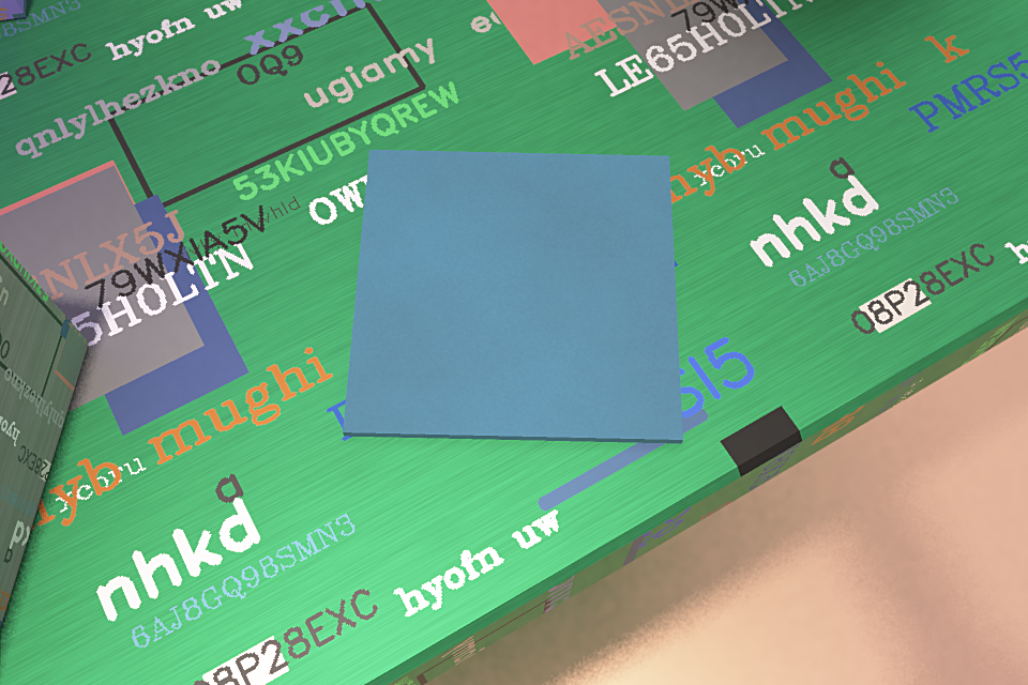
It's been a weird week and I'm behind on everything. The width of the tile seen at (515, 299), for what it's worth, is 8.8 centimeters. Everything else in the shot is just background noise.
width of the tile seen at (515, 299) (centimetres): 8.8
